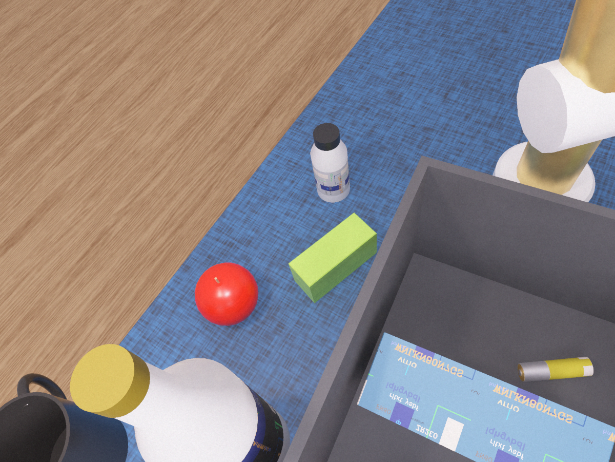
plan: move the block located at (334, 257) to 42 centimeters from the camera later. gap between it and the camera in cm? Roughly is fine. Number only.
50
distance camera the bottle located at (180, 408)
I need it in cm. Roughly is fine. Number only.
25
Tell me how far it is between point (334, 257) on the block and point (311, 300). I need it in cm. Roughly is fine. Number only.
7
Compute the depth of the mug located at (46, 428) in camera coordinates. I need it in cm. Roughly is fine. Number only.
47
